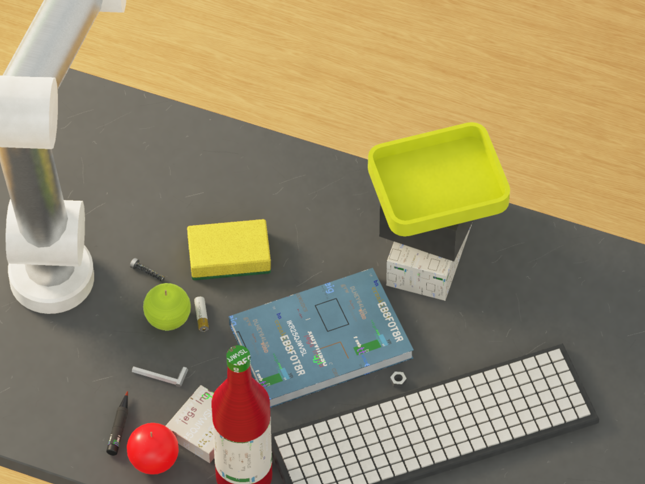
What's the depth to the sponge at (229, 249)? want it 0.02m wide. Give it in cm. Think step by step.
Physical size ≈ 7.9 cm
Endpoints: (226, 222), (231, 276)
Size in pixels = √((231 − 226)² + (276 − 222)²) = 54 px
Focal length ≈ 3030 px
Depth = focal length × physical size / size in pixels = 3030 × 7.9 / 54 = 443.3 cm
